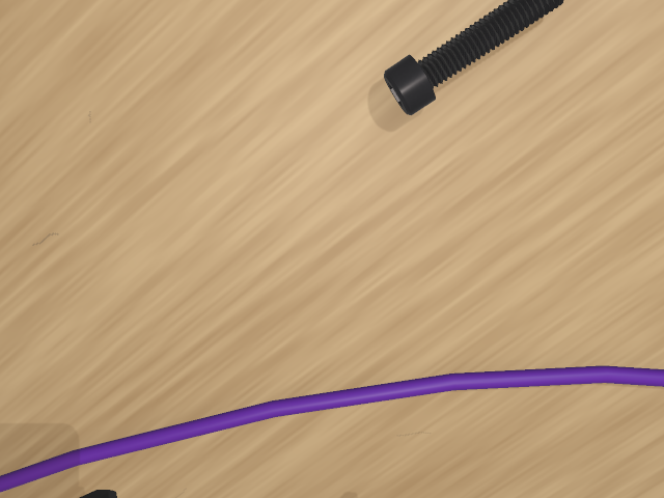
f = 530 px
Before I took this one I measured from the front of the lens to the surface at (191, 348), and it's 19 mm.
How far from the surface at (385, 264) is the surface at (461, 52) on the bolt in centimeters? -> 7 cm
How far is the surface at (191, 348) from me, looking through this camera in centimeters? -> That 19 mm doesn't fit this picture. I'd estimate 19 cm.
